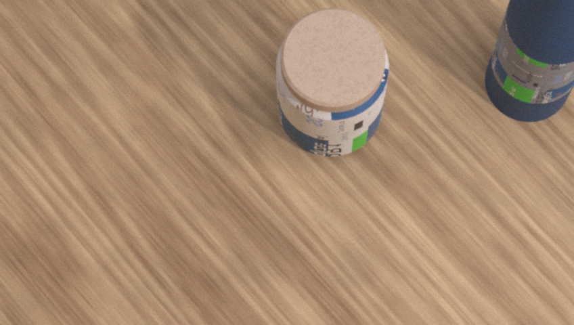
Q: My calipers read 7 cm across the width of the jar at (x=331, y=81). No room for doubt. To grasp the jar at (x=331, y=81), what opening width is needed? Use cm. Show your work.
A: Actual span ≈ 7.0 cm, as given
So the width is 7.0 cm.
